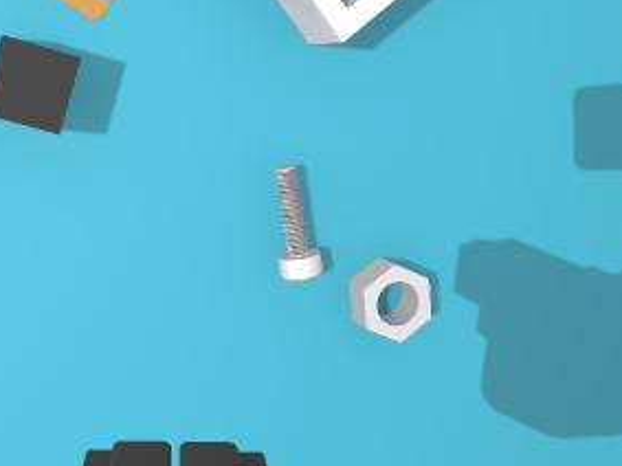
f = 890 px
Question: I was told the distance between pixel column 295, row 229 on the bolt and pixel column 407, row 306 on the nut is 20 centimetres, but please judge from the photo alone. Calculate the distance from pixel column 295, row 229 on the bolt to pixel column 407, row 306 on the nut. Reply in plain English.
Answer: I get 5.7 centimetres.

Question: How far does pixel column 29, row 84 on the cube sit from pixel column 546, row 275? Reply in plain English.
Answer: The distance is about 21.8 centimetres.

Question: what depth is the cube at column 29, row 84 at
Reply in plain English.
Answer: The depth is 26.4 centimetres.

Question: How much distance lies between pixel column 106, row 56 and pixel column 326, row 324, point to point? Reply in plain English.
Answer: Looks like 13 centimetres.

